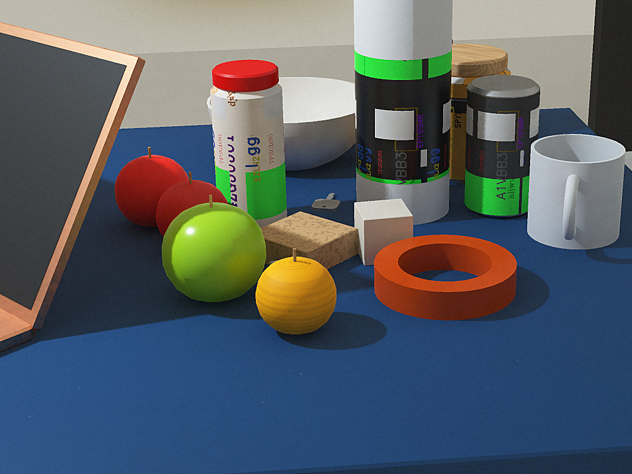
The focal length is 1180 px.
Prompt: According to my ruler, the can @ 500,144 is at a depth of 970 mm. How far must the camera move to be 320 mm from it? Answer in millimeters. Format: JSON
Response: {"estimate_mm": 650}

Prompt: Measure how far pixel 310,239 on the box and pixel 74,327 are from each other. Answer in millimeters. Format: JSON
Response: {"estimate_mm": 192}

